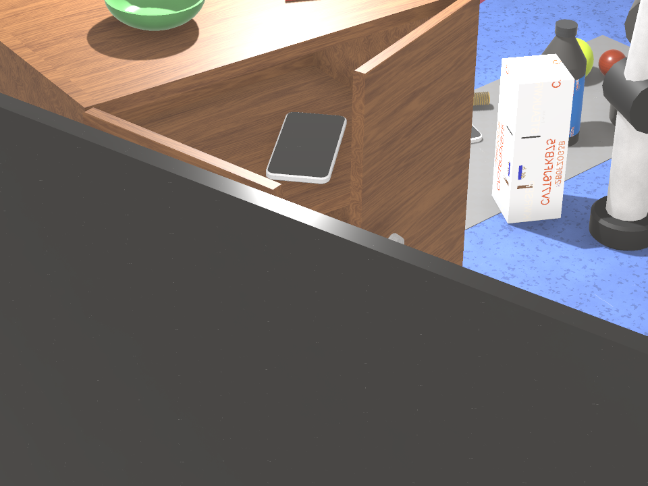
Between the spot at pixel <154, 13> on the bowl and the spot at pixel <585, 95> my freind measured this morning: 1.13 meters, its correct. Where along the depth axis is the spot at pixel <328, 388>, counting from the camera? 1.72 meters.
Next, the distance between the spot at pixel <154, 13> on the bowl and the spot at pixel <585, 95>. No need to estimate: it's 1.13 meters.
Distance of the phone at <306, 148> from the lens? That's 2.3 meters.
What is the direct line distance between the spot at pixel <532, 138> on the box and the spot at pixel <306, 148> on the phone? 0.44 meters
